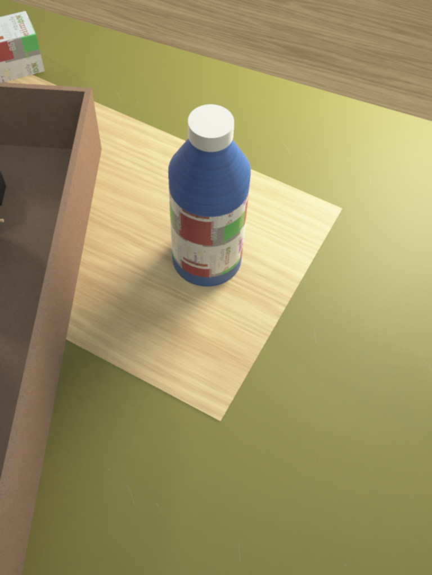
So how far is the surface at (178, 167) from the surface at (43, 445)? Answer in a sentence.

Going straight from the surface at (178, 167) to the surface at (43, 445) covers 8.6 inches.

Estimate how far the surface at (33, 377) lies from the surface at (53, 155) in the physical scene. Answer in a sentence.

The 3D distance between the surface at (53, 155) and the surface at (33, 377) comes to 10.2 inches.

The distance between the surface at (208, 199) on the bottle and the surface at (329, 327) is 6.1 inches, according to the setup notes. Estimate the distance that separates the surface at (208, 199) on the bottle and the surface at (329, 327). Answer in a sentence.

From the surface at (208, 199) on the bottle to the surface at (329, 327) it is 6.1 inches.

